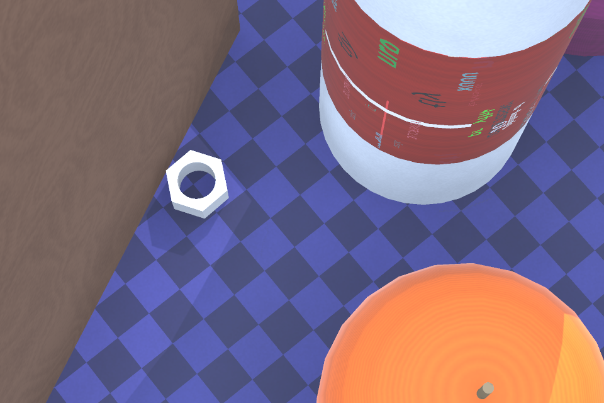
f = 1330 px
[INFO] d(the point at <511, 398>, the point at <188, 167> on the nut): 13 cm
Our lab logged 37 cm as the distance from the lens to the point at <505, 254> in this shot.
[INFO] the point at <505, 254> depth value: 37 cm
